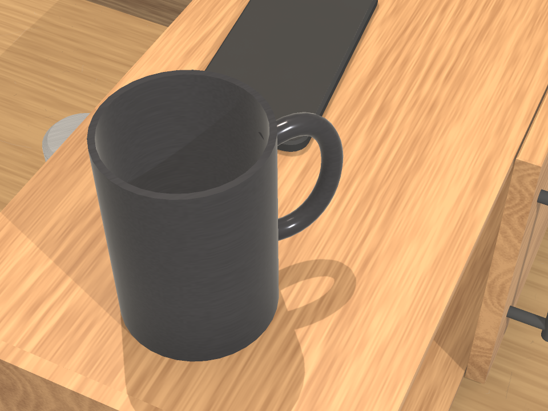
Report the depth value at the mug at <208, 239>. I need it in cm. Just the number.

39.1

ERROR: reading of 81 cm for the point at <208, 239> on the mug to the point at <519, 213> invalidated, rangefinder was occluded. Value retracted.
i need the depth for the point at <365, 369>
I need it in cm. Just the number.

44.6

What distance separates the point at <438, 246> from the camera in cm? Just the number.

49.4

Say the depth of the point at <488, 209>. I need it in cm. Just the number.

51

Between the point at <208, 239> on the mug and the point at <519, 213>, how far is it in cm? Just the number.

23.6

